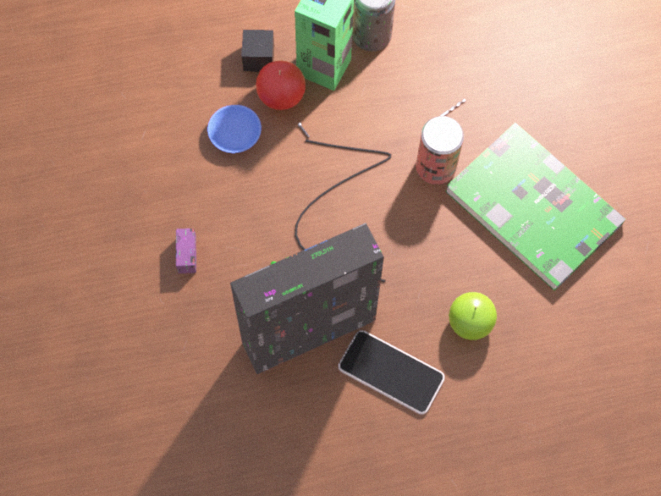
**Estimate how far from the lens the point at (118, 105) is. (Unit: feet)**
Along the camera's viewing axis, the point at (118, 105) is 6.8 feet out.

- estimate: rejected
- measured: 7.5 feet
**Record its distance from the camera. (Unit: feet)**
Seen from the camera, the point at (118, 105) lies at a depth of 7.5 feet.

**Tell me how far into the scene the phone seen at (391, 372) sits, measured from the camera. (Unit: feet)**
The scene depth at the phone seen at (391, 372) is 6.9 feet.

